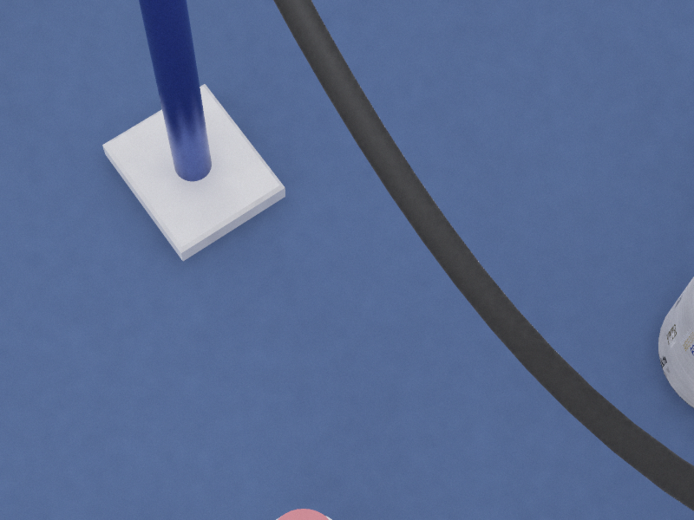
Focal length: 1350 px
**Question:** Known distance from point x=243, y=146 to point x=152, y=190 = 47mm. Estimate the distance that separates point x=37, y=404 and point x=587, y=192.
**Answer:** roughly 271mm

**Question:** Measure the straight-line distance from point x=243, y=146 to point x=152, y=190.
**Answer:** 47mm

